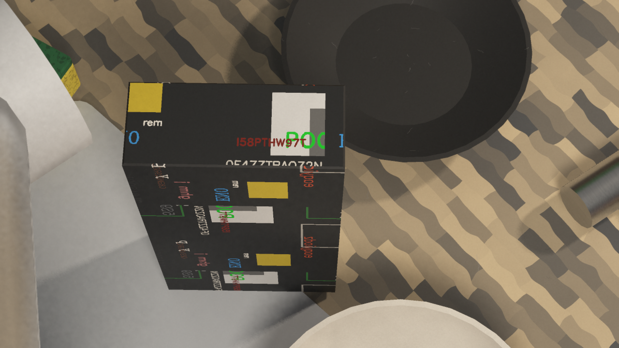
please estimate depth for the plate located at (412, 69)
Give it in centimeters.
Looks like 69.2 cm.
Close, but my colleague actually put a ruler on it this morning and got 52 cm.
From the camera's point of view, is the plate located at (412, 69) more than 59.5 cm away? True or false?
false
